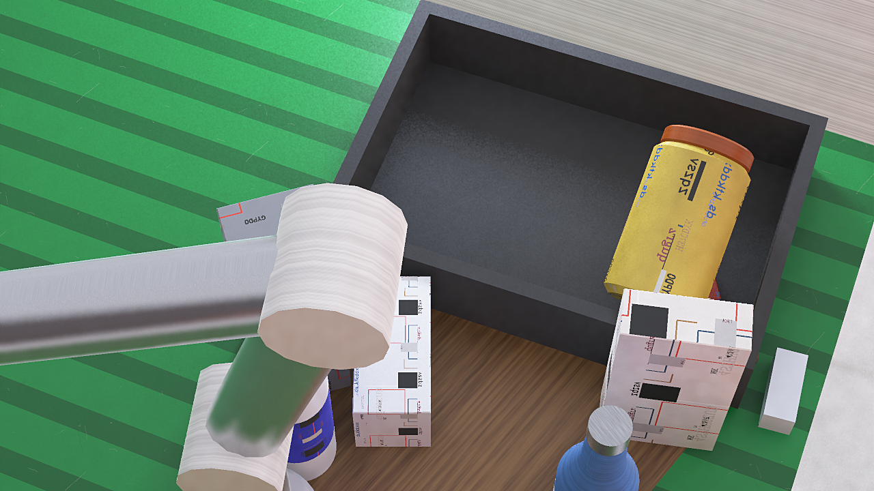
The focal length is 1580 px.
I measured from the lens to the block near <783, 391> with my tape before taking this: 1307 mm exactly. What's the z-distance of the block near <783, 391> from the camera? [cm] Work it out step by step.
Depth ≈ 130.7 cm (your figure)
No estimate is needed, so the answer is 130.7 cm.
